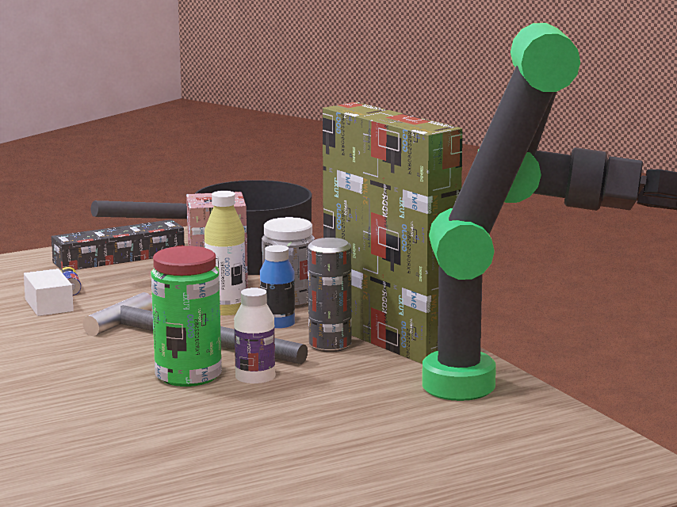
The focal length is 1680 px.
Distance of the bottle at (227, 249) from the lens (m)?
2.18 m

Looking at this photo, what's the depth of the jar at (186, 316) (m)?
1.93 m

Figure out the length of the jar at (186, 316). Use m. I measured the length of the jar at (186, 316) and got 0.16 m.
0.16 m

